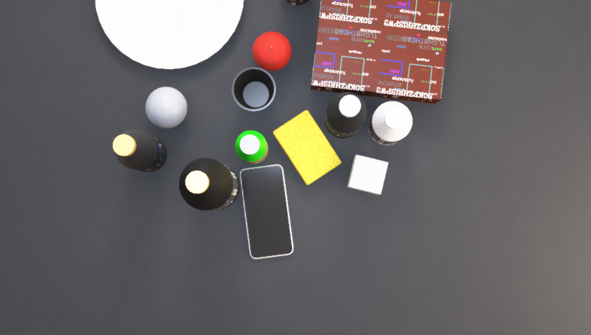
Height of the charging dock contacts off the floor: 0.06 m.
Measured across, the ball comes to 0.06 m.
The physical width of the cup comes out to 0.07 m.
